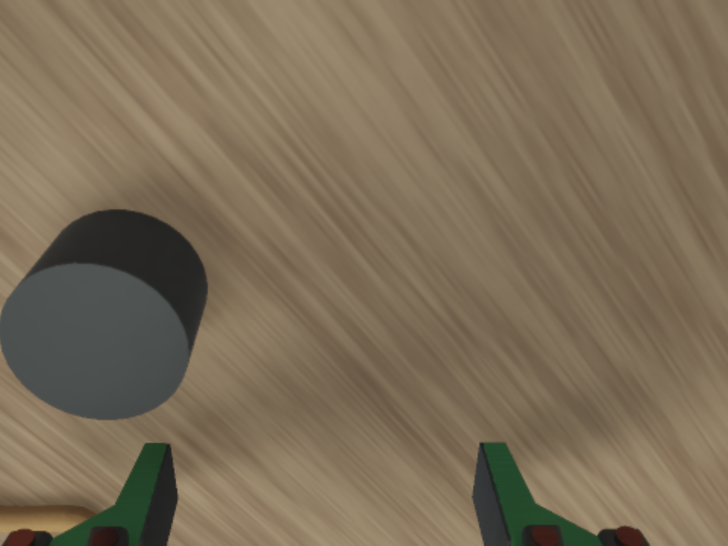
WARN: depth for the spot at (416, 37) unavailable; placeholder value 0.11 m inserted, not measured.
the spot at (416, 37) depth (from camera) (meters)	0.114
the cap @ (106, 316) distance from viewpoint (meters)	0.109
